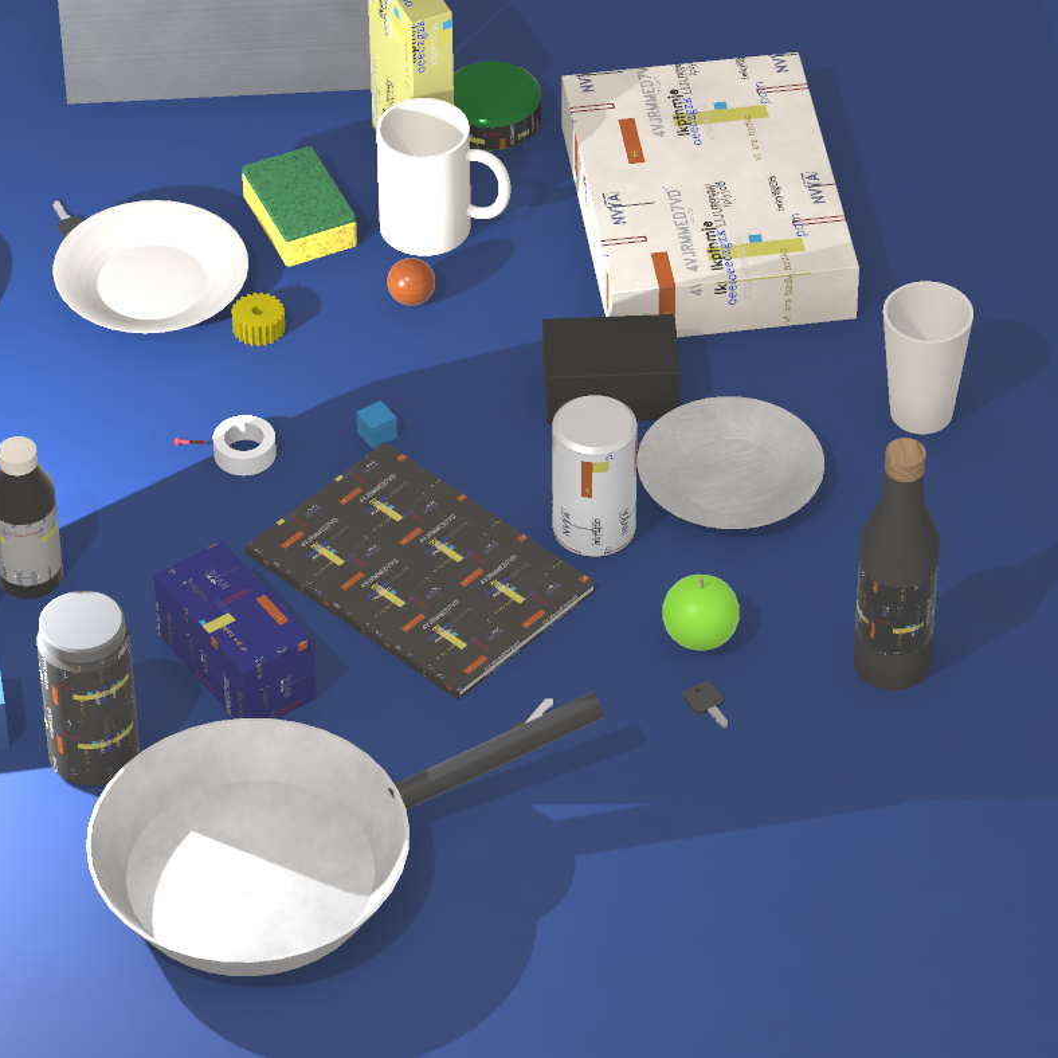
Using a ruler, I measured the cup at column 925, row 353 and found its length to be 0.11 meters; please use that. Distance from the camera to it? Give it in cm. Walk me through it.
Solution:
Real size = 11.0 cm (your figure)
Endpoints: (928, 282), (928, 433)
Apparent size = 433 - 282 = 151 px
Focal length ≈ 5270 px
Depth = focal length * real size / apparent size = 5270 * 11.0 / 151 = 383.9 cm
